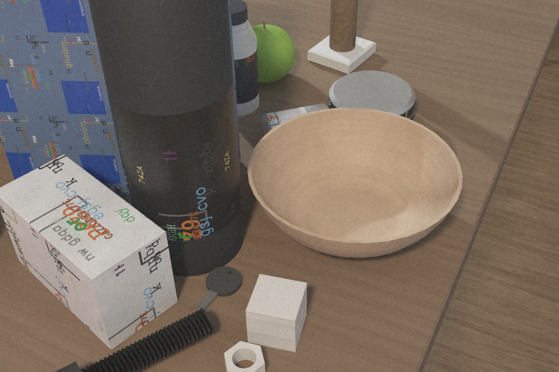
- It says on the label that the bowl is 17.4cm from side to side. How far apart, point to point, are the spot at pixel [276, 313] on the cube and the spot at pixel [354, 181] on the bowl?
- 19.8cm
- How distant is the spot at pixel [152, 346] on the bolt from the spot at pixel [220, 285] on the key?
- It comes to 8.8cm.
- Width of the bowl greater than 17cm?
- Yes.
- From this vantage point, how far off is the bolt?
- Depth: 50.2cm.
